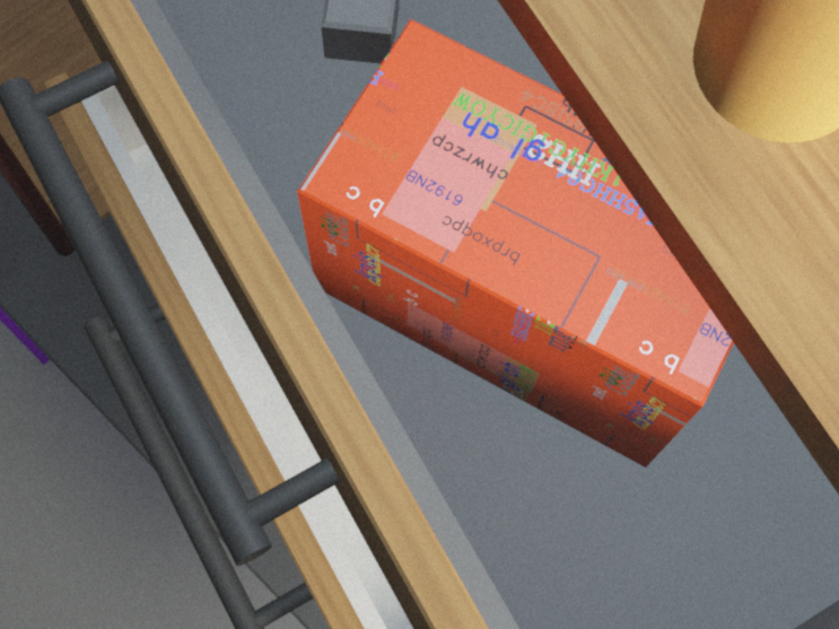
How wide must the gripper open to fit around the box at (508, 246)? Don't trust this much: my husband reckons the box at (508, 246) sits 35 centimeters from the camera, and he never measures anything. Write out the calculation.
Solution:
Distance from the camera ≈ 33.4 cm
Opposite edges: (334, 134), (730, 350)
Apparent size = √((730 - 334)² + (350 - 134)²) = 451 px
Focal length ≈ 1250 px
True size = distance from the camera × apparent size / focal length = 33.4 × 451 / 1250 = 12.1 cm
